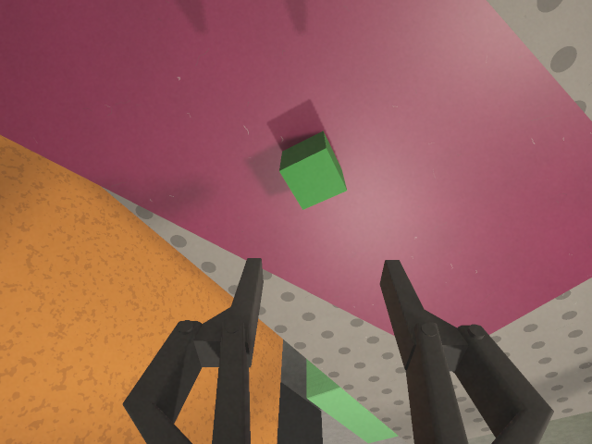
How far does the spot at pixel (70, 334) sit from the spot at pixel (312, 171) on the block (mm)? 527 mm.
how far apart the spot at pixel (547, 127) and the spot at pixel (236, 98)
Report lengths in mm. 231 mm.
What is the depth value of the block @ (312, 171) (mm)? 212 mm.
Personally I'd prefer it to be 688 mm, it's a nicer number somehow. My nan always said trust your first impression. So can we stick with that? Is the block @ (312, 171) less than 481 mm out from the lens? Yep.
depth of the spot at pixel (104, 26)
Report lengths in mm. 196 mm.
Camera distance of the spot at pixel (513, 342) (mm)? 378 mm.
